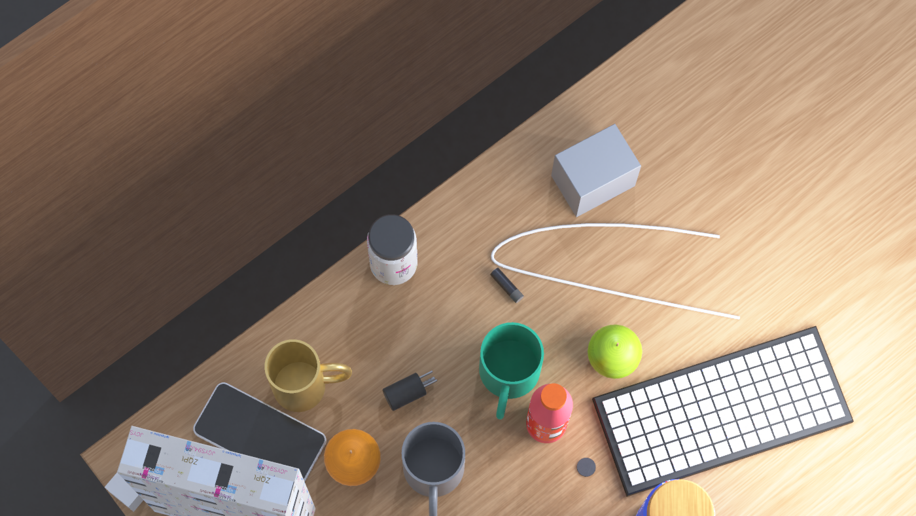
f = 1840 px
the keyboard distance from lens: 230 cm
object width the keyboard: 13 cm
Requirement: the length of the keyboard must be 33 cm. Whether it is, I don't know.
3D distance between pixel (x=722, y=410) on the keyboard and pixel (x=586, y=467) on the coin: 18 cm
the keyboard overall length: 30 cm
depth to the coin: 229 cm
